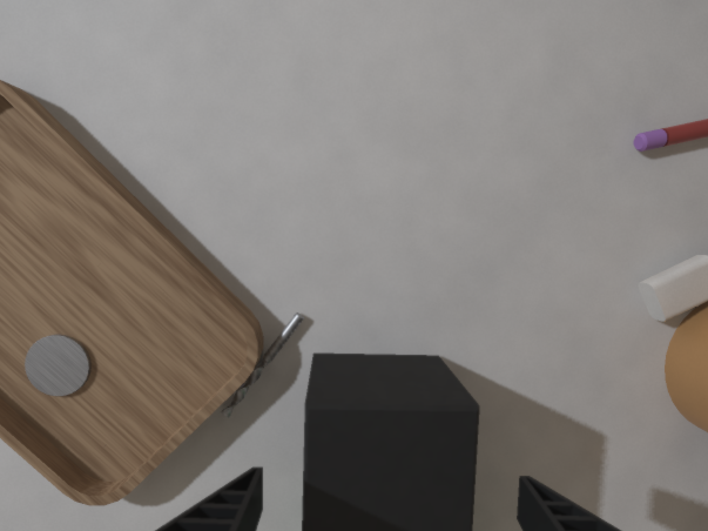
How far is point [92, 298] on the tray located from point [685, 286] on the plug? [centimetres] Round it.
Between point [92, 298] on the tray and point [685, 286] on the plug, the distance is 24 cm.
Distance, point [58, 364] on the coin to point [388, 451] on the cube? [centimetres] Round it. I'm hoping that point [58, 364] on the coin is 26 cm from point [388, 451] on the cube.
The straight-line distance between point [58, 364] on the coin and point [388, 451] on the cube is 14 cm.
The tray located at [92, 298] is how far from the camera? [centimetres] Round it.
The tray located at [92, 298] sits 17 cm from the camera.
